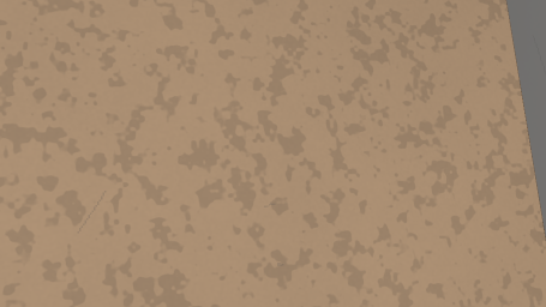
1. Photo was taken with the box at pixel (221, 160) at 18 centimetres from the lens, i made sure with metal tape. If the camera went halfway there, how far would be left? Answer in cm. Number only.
9
